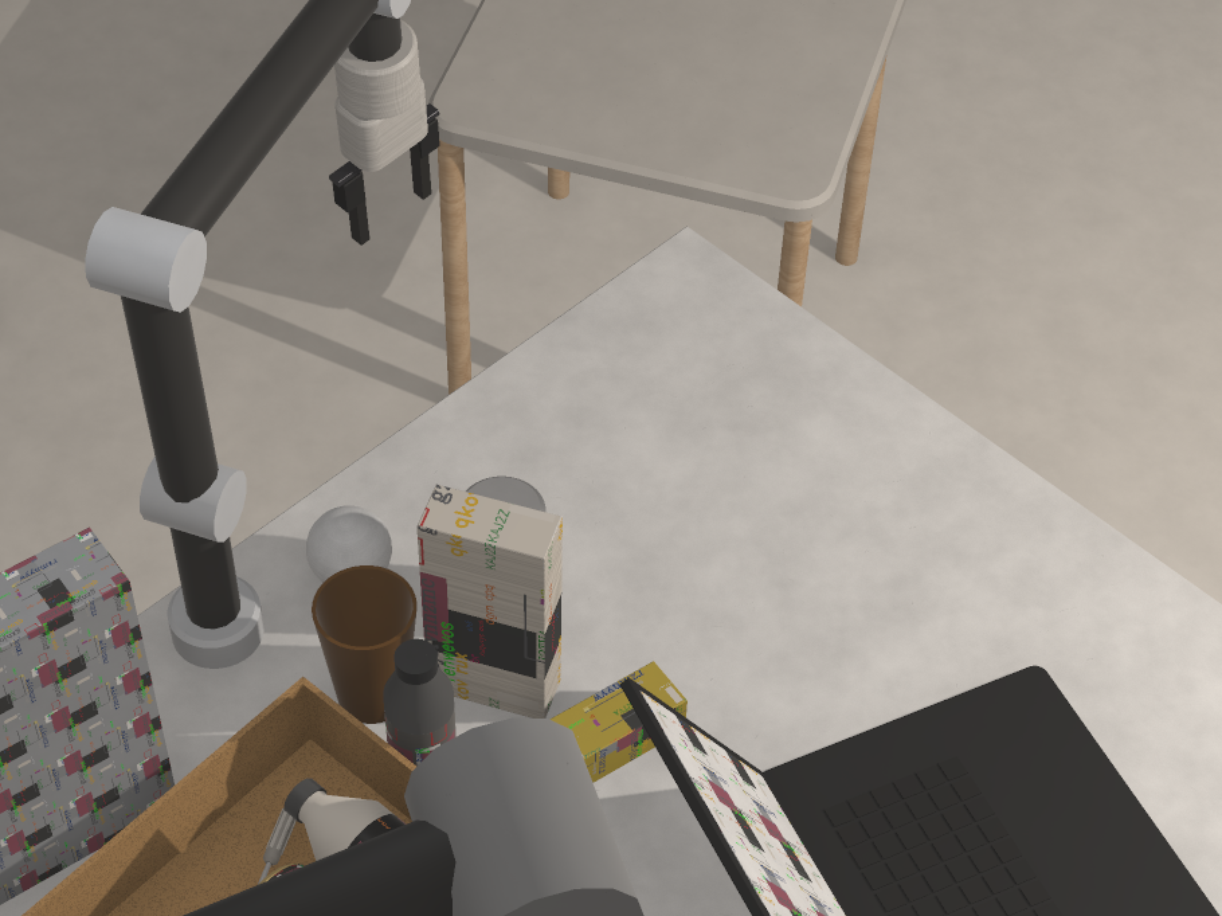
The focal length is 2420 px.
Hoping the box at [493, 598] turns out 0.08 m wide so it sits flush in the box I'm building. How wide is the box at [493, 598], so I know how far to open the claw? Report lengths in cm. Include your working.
Depth ~ 173.8 cm
Edges: (422, 600), (561, 602)
Apparent span = sqrt((561 - 422)**2 + (602 - 600)**2) = 139 px
Physical span = depth * apparent span / focal length = 173.8 * 139 / 2420 = 10.0 cm
